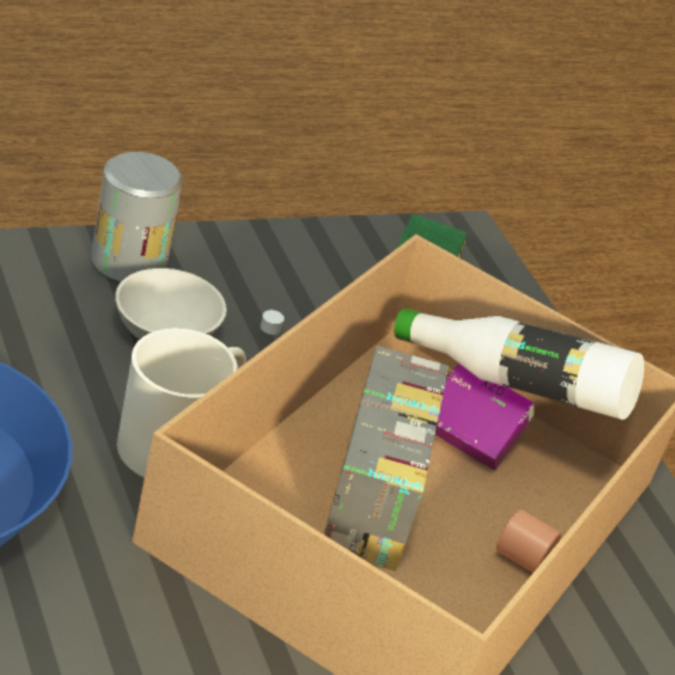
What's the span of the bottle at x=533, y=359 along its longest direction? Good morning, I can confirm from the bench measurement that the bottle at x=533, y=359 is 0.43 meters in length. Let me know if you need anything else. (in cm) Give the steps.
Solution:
Actual size = 43.0 cm (from the question)
There's nothing to calculate: the length is 43.0 cm.
